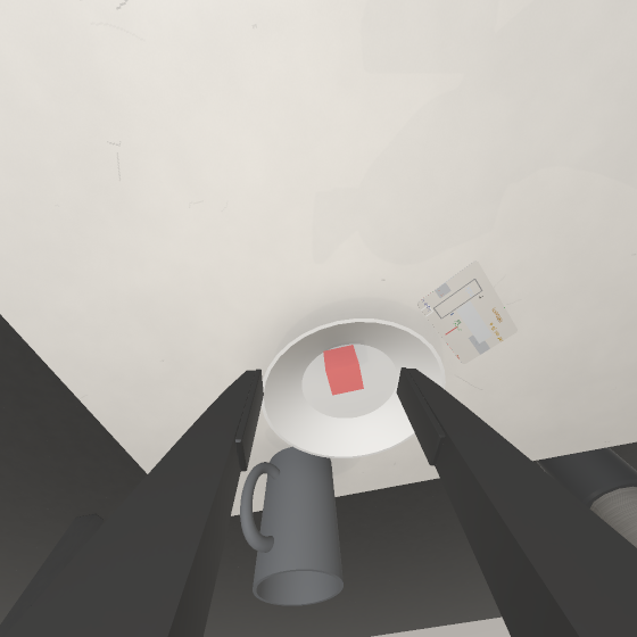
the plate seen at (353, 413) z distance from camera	25.3 centimetres.
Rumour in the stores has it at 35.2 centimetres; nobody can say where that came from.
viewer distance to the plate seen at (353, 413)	25.3 centimetres.
